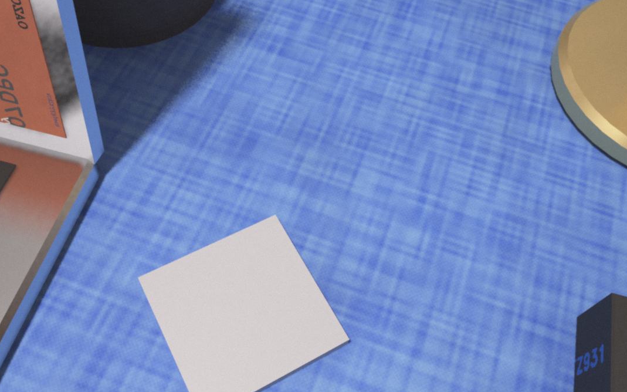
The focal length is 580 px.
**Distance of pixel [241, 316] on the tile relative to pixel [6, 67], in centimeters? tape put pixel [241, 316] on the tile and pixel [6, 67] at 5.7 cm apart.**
5.7 cm

